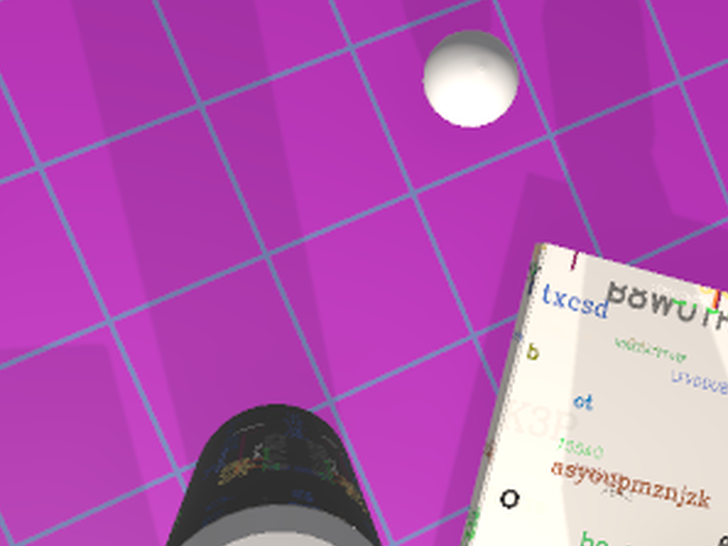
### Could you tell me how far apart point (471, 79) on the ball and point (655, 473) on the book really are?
Approximately 15.7 centimetres.

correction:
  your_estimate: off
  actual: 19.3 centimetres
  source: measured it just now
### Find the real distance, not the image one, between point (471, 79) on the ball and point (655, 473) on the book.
Based on your figure, 19.3 centimetres.

